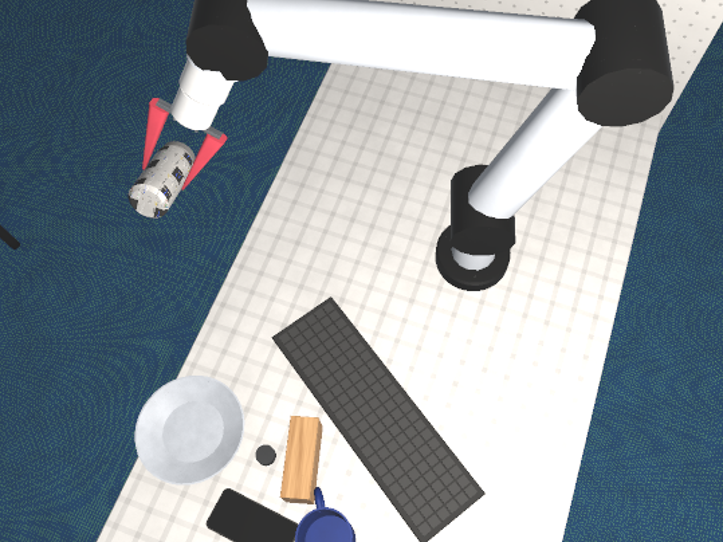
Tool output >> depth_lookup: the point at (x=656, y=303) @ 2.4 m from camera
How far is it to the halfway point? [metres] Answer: 1.2 m
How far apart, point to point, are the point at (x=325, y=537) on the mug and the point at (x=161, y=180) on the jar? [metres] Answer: 0.735 m
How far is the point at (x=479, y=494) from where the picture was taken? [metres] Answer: 1.349 m
